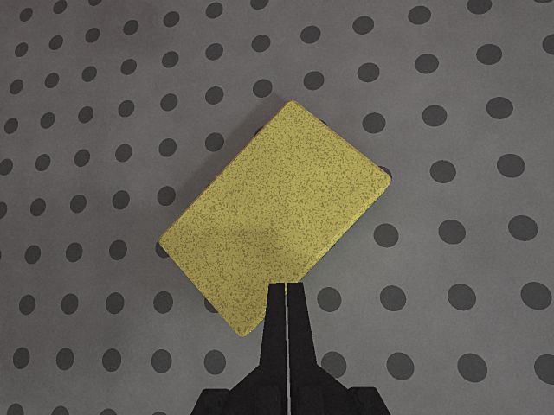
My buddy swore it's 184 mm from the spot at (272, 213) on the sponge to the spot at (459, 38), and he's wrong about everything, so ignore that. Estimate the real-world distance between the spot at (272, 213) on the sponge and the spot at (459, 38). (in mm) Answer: ~161 mm
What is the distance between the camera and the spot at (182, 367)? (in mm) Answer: ~180 mm
